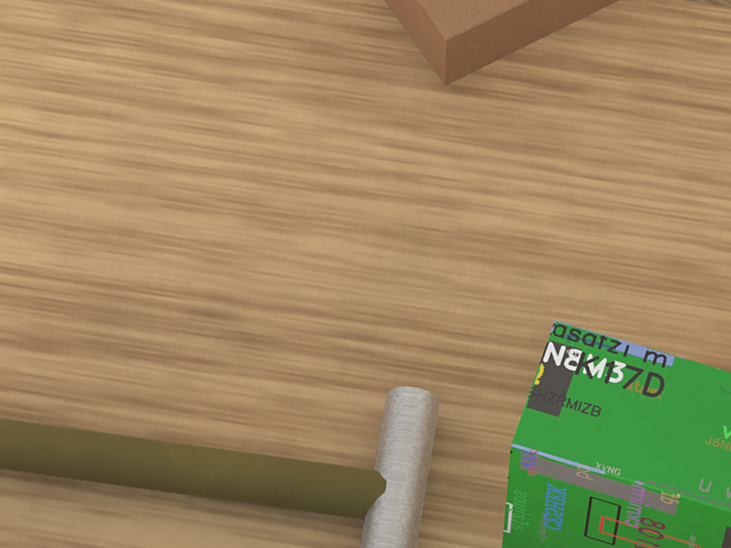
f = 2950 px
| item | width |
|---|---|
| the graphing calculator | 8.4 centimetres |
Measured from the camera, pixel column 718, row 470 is 112.2 centimetres away.
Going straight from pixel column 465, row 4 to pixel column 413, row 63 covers 5.3 centimetres.
